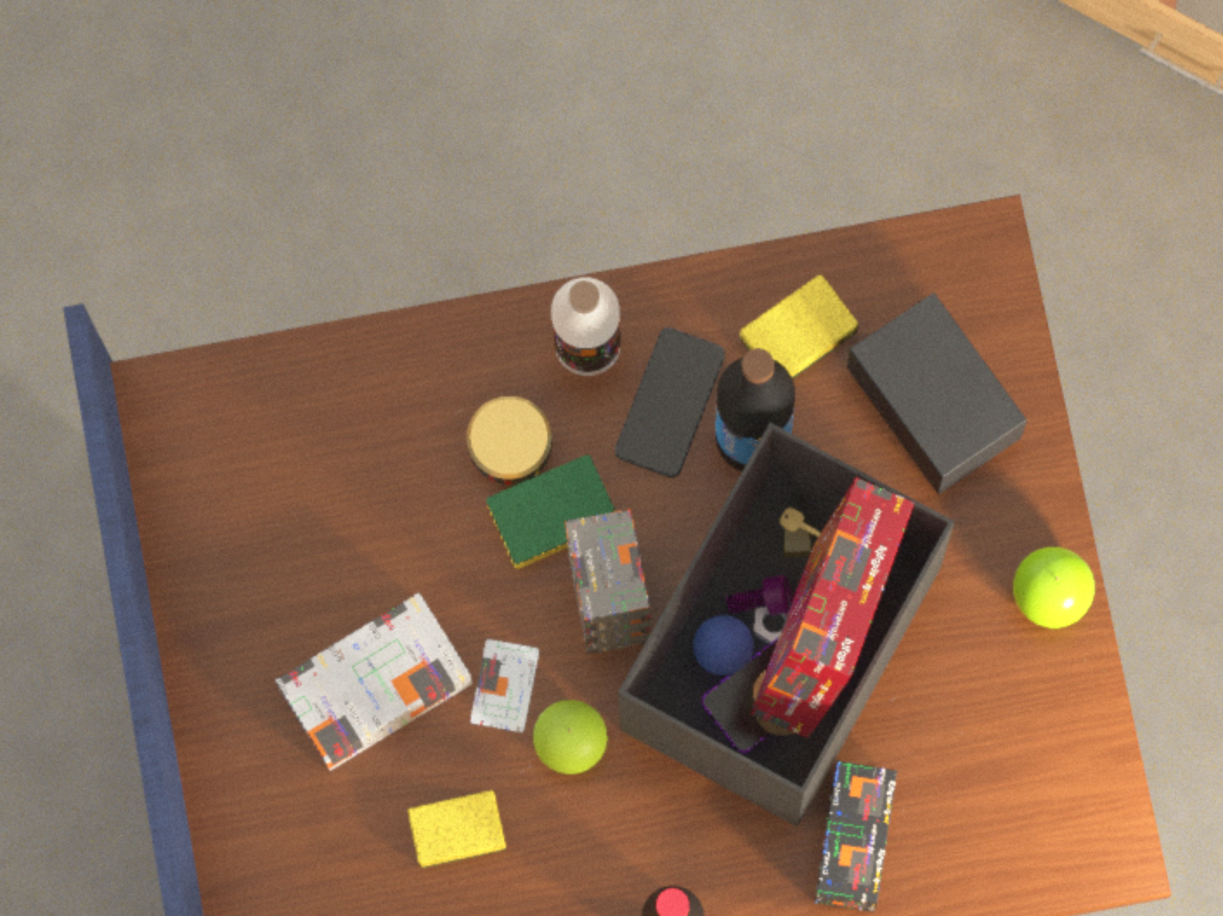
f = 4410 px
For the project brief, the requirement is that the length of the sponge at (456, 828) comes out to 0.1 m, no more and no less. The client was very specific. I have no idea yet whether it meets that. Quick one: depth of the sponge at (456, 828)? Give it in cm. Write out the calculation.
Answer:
True span ≈ 8.5 cm
Opposite edges: (415, 838), (499, 819)
Apparent span = sqrt((499 - 415)^2 + (838 - 819)^2) = 86 px
Depth = focal length * true span / apparent span = 4410 * 8.5 / 86 = 435.9 cm
